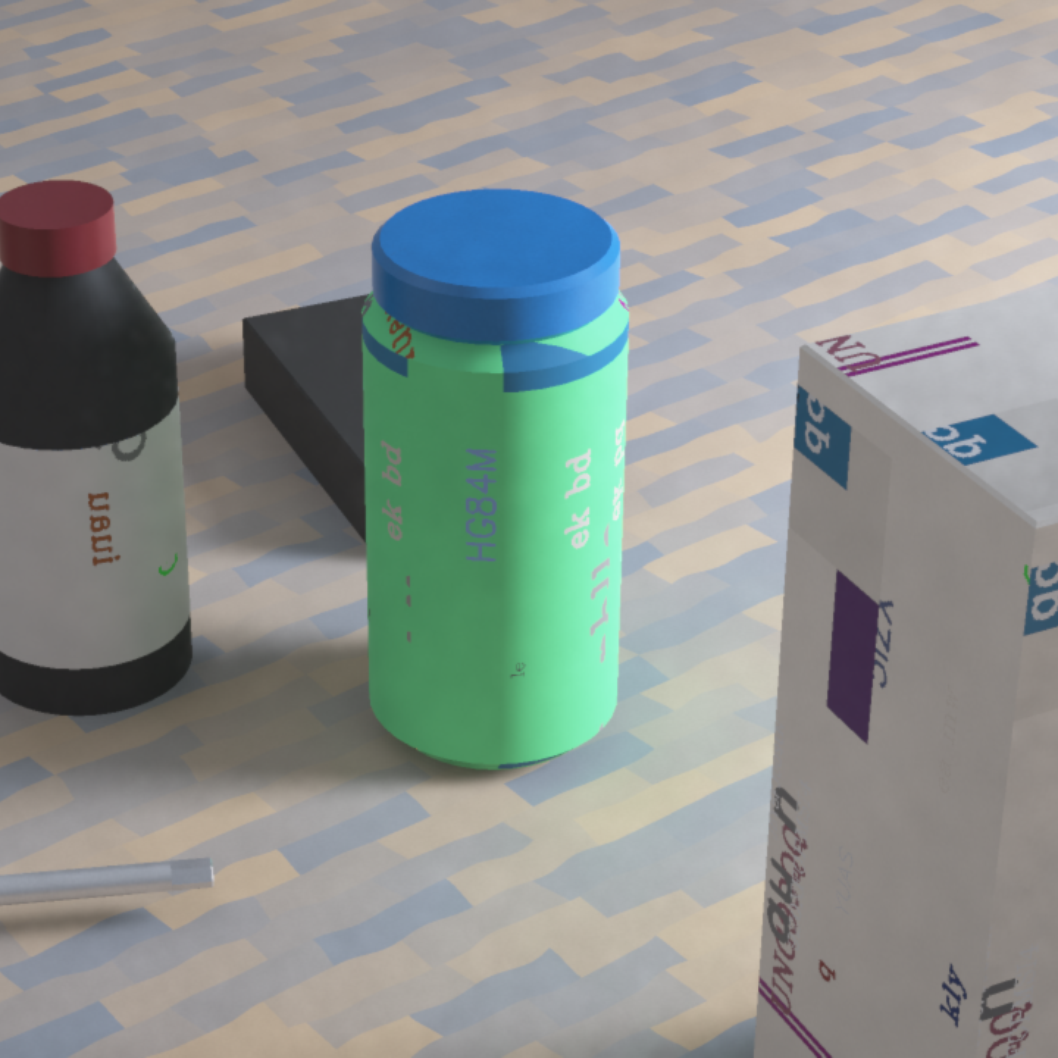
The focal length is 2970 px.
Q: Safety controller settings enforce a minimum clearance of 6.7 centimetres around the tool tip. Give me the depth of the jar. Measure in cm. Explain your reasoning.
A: True size ~ 6.4 cm
Edges: (365, 479), (623, 479)
Size in the image = 623 - 365 = 258 px
Distance from the camera = focal length * true size / size in the image = 2970 * 6.4 / 258 = 73.7 cm
